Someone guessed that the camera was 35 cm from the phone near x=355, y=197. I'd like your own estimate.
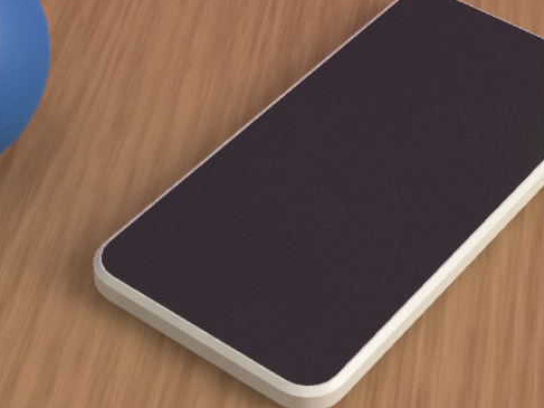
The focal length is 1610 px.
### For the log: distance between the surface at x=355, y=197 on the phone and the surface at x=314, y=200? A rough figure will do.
~1 cm

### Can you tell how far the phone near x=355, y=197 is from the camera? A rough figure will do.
~40 cm

